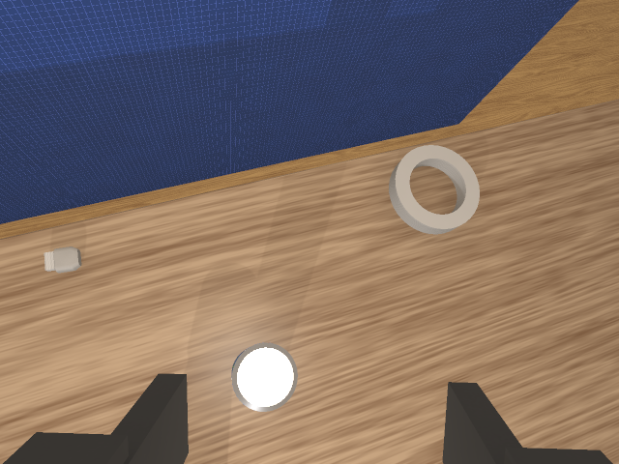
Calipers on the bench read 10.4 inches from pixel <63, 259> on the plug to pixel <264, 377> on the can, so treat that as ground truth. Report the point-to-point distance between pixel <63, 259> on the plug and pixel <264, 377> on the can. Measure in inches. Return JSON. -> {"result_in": 10.4}
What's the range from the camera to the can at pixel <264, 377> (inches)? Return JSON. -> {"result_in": 13.8}
